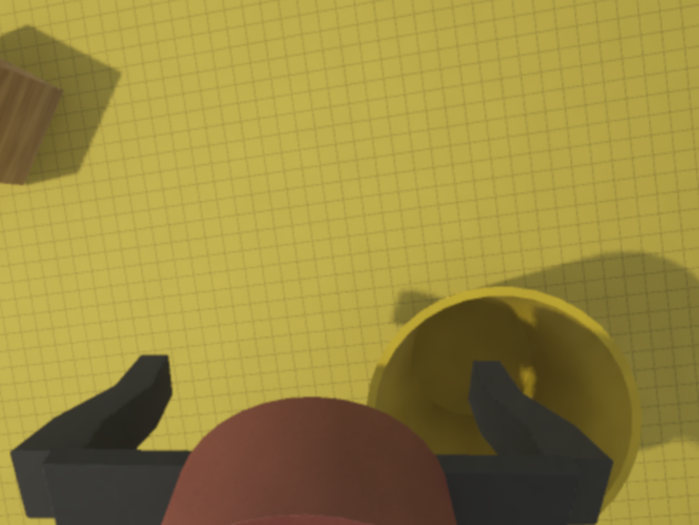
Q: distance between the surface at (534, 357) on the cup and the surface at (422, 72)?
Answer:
0.148 meters
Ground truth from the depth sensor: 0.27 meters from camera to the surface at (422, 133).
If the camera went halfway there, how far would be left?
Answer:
0.135 meters
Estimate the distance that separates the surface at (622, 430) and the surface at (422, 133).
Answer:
0.157 meters
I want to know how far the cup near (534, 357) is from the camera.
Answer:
0.266 meters
